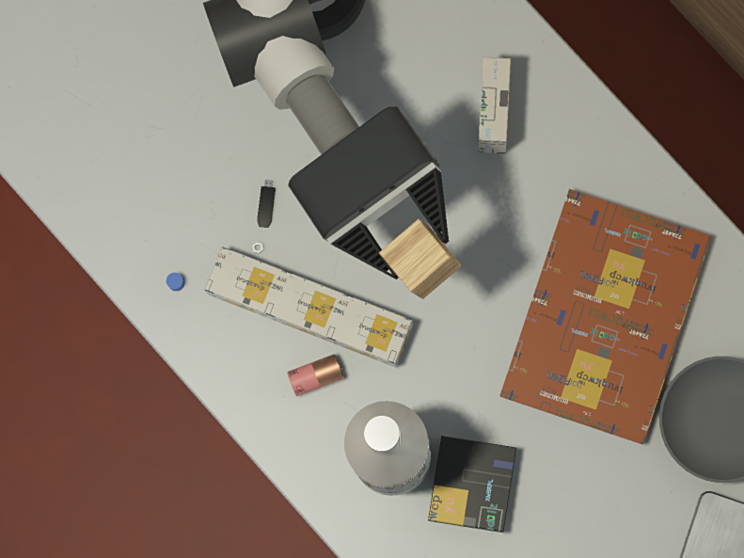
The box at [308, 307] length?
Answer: I make the box at [308, 307] about 0.2 meters.
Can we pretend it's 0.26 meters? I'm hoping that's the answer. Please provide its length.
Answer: 0.2 meters, roughly.
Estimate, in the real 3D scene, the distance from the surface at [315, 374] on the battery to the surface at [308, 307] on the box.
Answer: They're about 0.07 meters apart.
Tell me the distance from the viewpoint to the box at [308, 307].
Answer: Approximately 2.44 meters.
